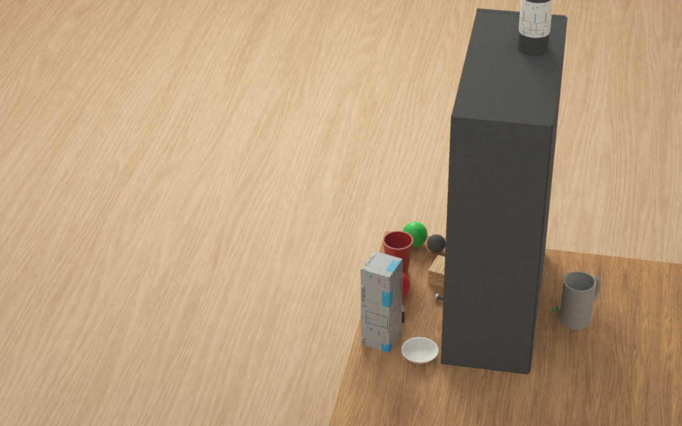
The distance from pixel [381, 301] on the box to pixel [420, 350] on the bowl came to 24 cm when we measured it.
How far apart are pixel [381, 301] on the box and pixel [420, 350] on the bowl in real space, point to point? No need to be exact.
The stated value is 24 cm.
